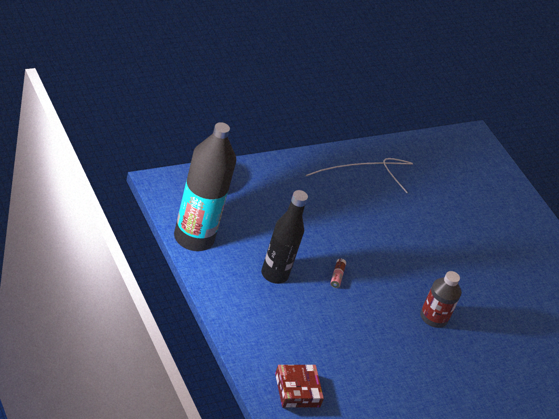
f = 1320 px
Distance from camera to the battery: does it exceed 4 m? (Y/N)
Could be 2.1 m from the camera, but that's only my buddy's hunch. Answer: N
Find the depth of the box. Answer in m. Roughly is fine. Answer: 2.5 m from the camera.
